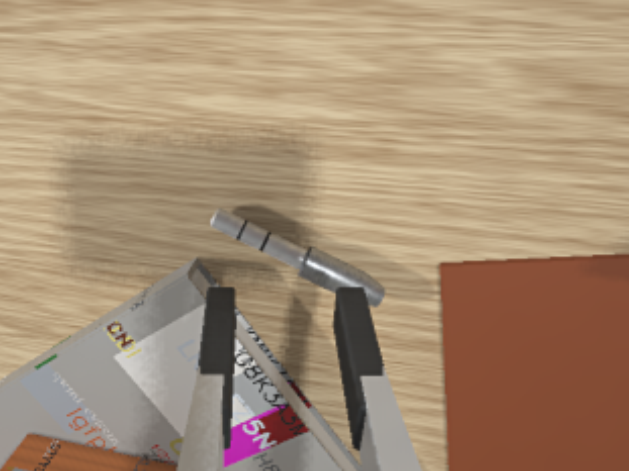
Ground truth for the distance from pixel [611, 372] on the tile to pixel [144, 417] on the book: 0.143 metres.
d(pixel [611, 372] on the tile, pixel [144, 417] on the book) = 0.143 metres
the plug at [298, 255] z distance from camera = 0.158 metres
